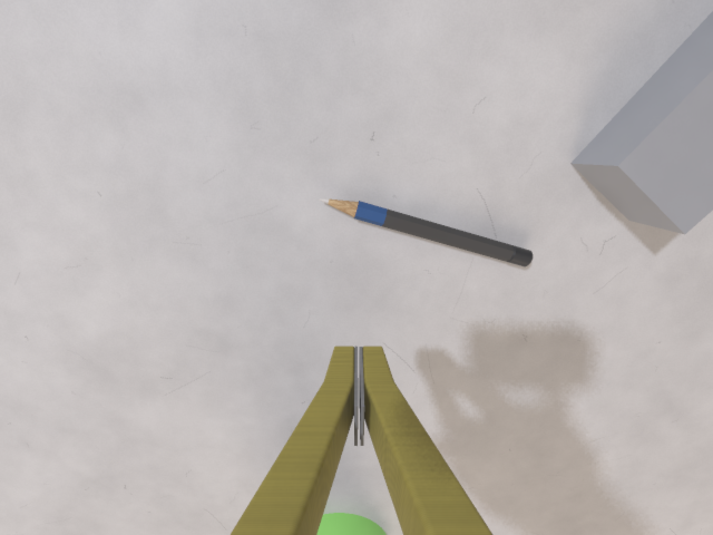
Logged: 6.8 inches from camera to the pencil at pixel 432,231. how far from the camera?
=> 6.8 inches.
